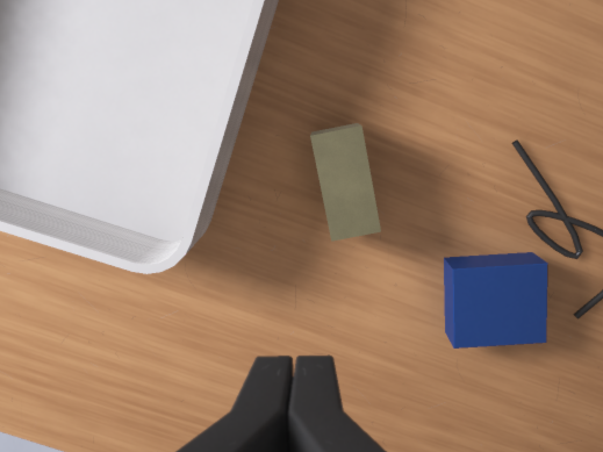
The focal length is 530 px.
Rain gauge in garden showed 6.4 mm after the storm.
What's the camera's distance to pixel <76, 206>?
about 463 mm
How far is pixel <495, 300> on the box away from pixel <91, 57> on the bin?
about 387 mm
